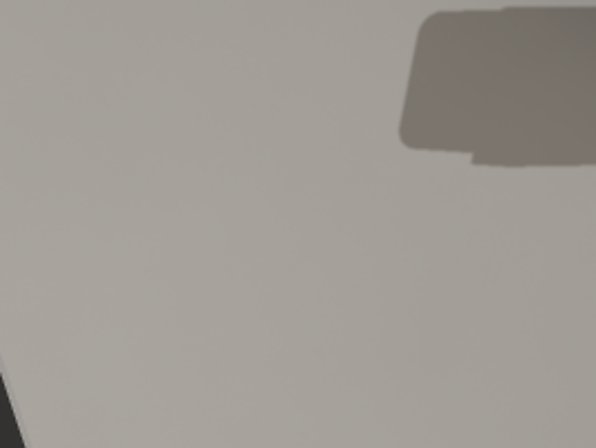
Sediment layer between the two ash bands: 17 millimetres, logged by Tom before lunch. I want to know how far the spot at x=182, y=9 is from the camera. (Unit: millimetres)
roughly 257 millimetres
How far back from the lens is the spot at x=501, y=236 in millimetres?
roughly 255 millimetres
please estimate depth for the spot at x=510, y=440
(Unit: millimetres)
roughly 256 millimetres
